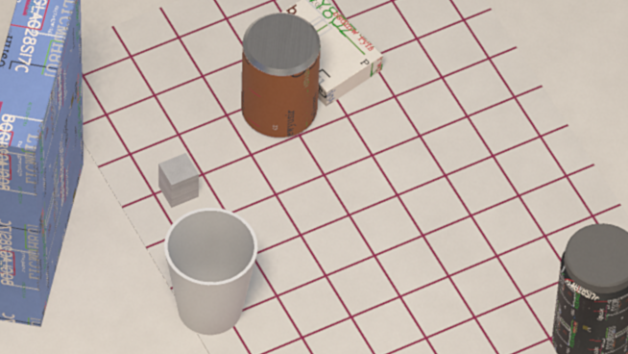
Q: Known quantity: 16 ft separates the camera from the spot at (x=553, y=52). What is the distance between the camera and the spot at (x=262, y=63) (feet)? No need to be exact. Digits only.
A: 16
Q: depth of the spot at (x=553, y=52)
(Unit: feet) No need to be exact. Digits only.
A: 16
